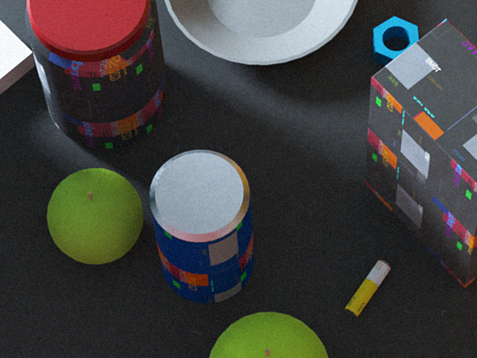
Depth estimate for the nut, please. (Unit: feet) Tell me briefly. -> 4.9 feet or so.
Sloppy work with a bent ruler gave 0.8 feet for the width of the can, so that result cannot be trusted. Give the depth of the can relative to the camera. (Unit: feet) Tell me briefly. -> The camera is 4.3 feet from the can.
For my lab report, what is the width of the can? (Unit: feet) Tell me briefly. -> I'd put it at 0.2 feet.
